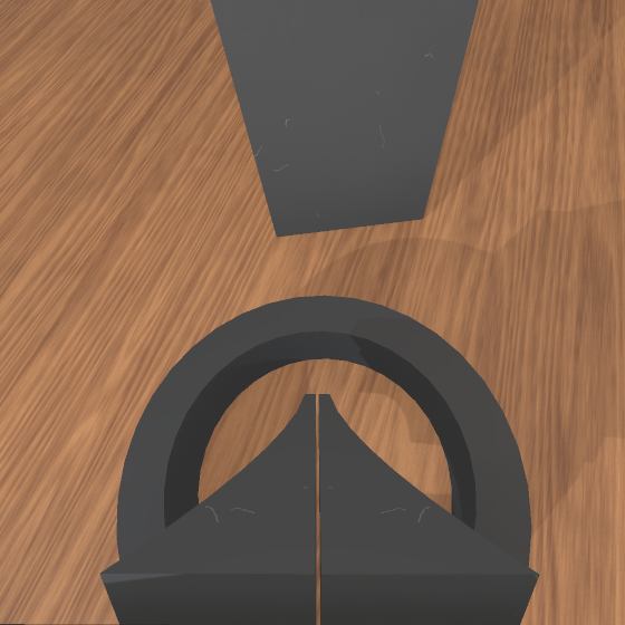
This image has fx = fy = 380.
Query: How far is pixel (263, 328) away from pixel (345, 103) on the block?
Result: 2.7 inches
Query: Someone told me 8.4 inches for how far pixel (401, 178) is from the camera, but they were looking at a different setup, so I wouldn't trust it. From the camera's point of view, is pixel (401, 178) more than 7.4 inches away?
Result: no
